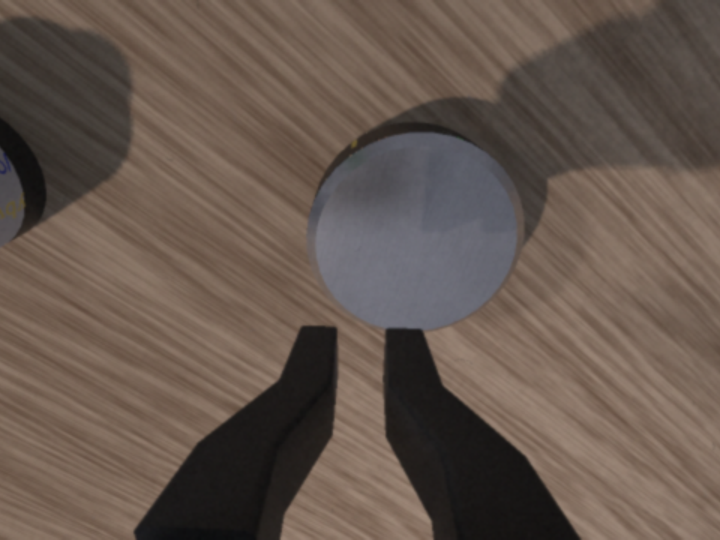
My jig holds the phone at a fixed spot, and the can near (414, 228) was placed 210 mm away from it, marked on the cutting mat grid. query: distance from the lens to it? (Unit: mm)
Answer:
210 mm
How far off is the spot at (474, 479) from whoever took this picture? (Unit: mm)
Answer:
87 mm
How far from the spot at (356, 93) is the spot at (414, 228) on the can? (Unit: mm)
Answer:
78 mm
